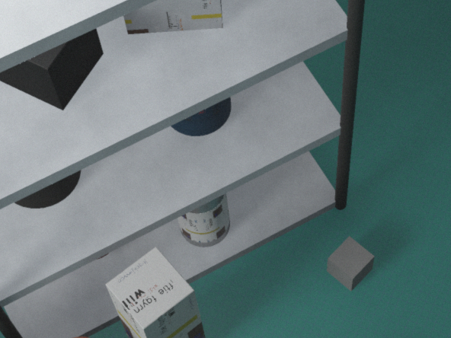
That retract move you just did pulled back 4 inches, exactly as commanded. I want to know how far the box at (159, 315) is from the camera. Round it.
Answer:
46 inches
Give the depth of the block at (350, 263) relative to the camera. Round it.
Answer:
55 inches
